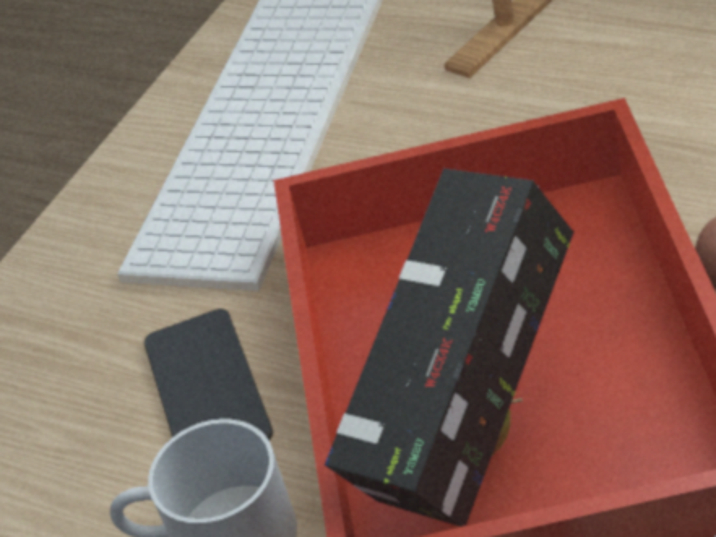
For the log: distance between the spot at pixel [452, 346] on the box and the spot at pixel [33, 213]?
approx. 183.8 cm
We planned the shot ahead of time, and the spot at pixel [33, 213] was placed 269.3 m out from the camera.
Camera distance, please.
About 269.3 cm, going by the photo. Is 269.3 m a typo?
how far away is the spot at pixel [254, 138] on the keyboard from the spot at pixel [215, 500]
approx. 40.7 cm
